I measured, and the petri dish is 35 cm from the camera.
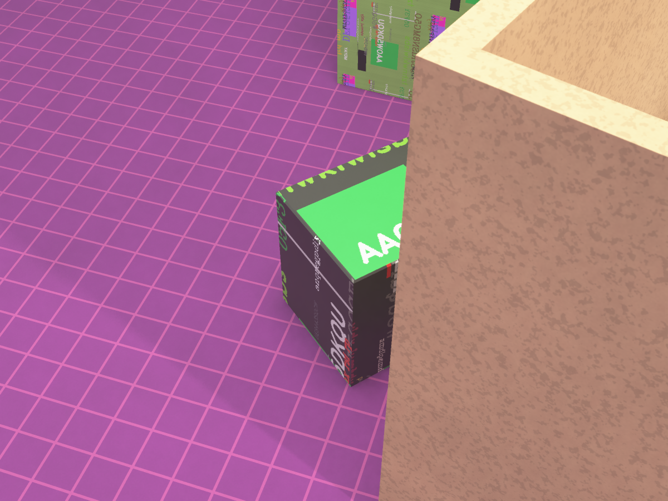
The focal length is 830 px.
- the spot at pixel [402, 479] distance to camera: 30.1 cm.
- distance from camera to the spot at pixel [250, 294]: 41.7 cm.
